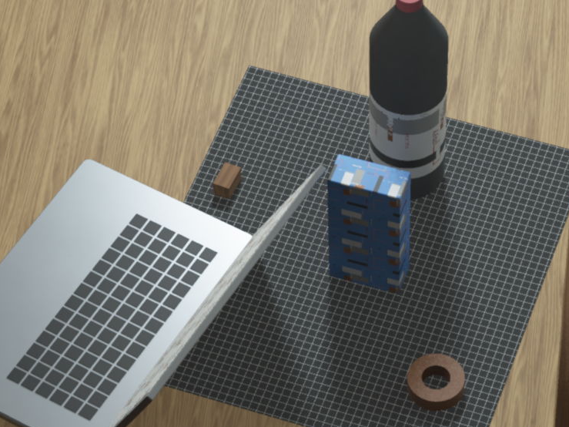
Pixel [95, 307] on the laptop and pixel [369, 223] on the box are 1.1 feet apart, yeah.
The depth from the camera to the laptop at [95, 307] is 10.6 feet.
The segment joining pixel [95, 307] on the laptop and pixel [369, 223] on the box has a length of 1.1 feet.
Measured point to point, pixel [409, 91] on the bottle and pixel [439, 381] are 1.1 feet apart.
